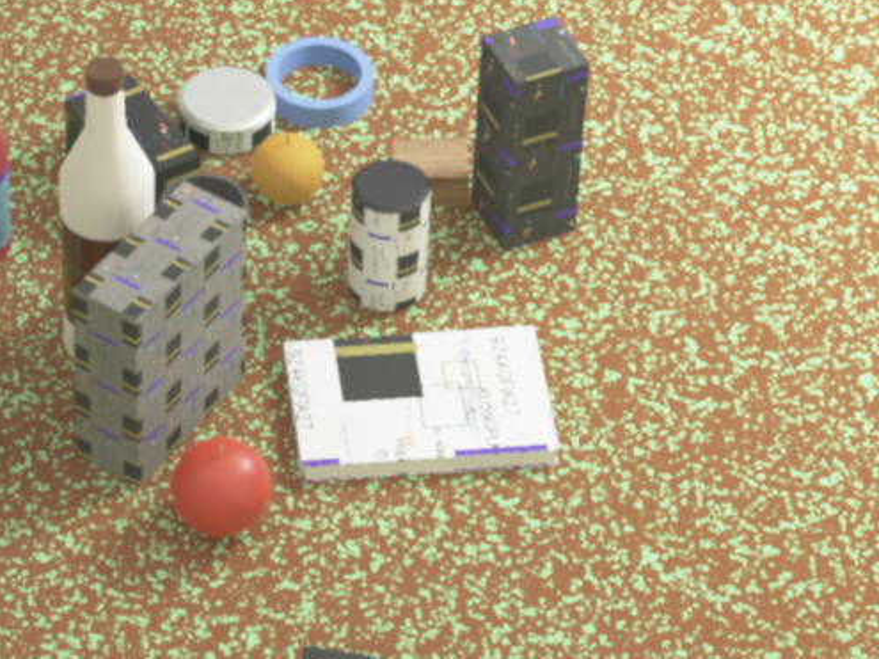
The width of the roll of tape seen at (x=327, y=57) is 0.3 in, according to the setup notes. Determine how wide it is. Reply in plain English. It looks closer to 0.3 feet, so I'd double-check that 0.3 in.
